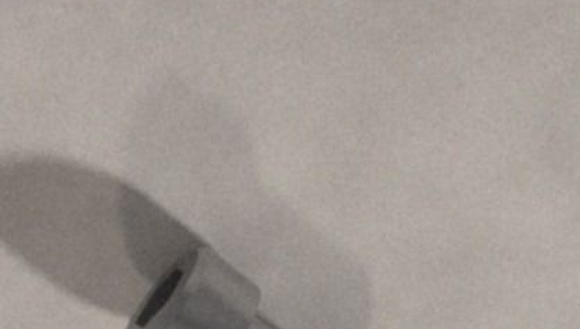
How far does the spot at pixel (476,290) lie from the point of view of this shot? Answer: 25 centimetres
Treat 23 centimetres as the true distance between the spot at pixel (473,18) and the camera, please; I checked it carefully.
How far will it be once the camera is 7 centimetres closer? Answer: 16 centimetres
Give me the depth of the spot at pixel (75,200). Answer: 25 centimetres
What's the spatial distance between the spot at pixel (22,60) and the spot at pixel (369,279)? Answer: 10 centimetres
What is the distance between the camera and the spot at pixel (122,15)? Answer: 23 centimetres
